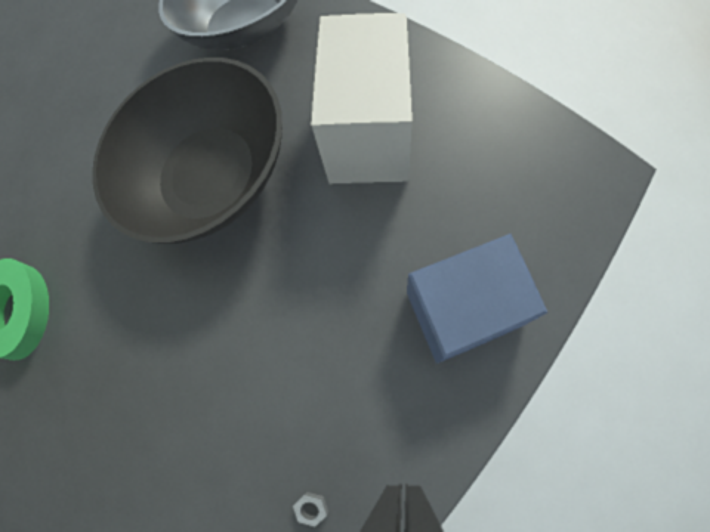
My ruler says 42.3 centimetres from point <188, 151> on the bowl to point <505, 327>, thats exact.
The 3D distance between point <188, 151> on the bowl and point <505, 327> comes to 42.3 centimetres.
